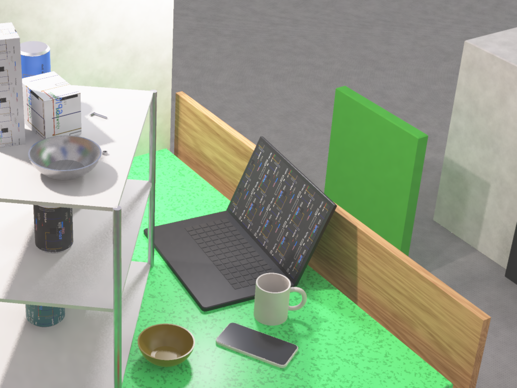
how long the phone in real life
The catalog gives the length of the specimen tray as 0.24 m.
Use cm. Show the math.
Distance: about 217.7 cm
Edge pixels: (221, 332), (292, 357)
Span in the image = sqrt((292 - 221)^2 + (357 - 332)^2) = 75 px
Focal length: about 1070 px
Actual span = distance * span in the image / focal length = 217.7 * 75 / 1070 = 15.3 cm
